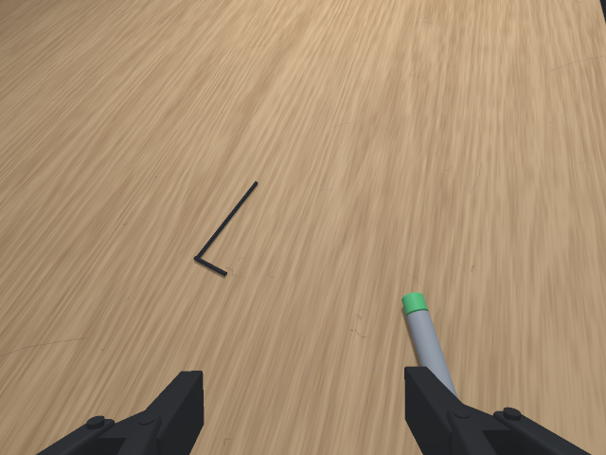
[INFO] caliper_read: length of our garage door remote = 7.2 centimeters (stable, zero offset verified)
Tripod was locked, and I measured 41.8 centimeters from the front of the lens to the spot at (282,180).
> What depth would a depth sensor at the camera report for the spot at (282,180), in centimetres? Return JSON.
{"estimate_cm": 41.8}
